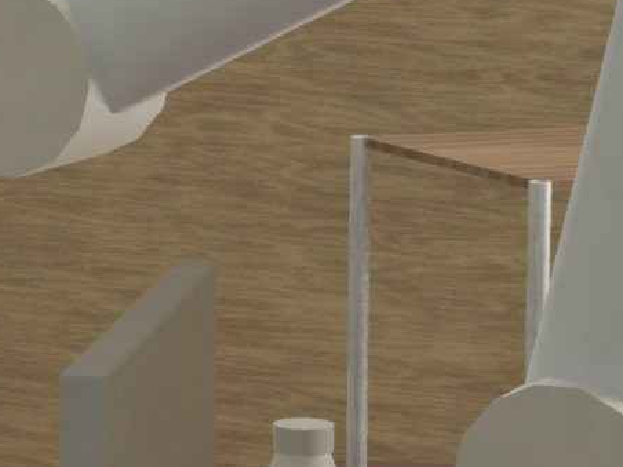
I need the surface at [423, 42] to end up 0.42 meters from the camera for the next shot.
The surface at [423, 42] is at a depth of 4.93 meters.
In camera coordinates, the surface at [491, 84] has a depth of 4.9 meters.
